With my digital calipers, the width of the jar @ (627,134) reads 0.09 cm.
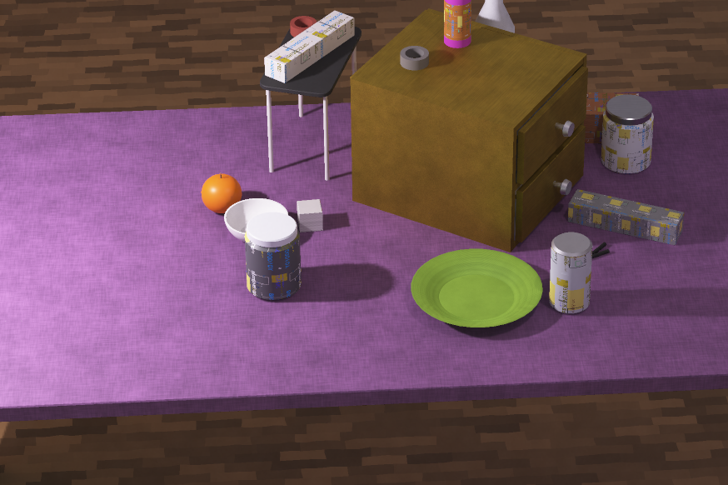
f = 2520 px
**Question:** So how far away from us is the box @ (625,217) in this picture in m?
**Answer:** About 4.24 m

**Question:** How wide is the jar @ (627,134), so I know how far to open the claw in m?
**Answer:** Roughly 0.09 m. The 0.09 cm figure must have the wrong number or unit.

